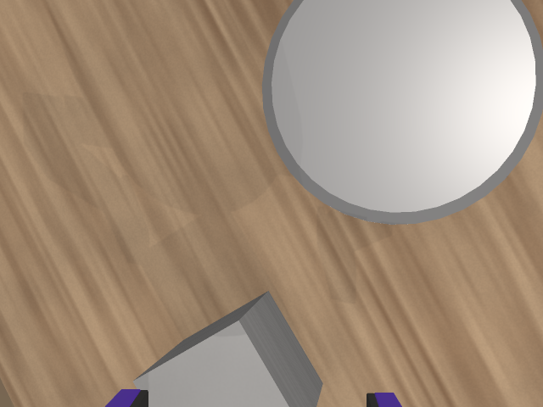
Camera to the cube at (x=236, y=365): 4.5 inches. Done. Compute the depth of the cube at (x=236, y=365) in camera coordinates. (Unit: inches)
Using the given value, 4.5 inches.
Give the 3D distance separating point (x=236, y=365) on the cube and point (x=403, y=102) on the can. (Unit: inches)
I get 2.8 inches.
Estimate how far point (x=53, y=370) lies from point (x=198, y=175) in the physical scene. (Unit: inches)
It comes to 3.1 inches.
